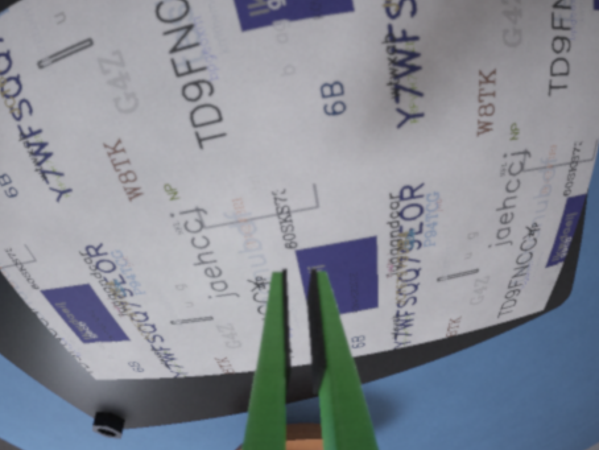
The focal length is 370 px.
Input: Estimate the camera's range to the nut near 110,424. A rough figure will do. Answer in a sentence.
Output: The nut near 110,424 sits 24 centimetres from the camera.
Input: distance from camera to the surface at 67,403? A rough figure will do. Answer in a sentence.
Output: Measured from the camera, the surface at 67,403 is 24 centimetres away.
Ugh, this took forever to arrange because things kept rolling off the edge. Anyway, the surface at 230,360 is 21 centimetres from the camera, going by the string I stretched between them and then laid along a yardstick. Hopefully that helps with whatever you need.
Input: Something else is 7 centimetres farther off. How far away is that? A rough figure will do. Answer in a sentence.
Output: That would be 28 centimetres.
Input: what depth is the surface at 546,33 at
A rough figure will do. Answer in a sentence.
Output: The surface at 546,33 is at a depth of 11 centimetres.
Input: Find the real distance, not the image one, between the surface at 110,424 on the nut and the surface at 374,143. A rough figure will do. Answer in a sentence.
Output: Measured in 3D, the distance from the surface at 110,424 on the nut to the surface at 374,143 is 29 centimetres.
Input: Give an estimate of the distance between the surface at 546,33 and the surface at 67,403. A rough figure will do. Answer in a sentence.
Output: The direct distance between the surface at 546,33 and the surface at 67,403 works out to 40 centimetres.
